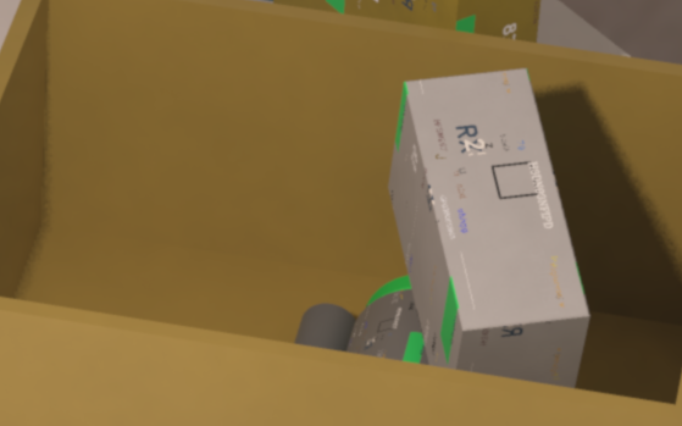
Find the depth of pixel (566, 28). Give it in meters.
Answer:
3.04 meters
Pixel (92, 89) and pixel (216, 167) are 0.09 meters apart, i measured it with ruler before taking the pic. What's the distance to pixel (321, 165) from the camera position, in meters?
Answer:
3.04 meters
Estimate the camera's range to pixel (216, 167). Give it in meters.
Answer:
3.05 meters
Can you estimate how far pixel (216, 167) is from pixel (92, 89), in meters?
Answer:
0.09 meters
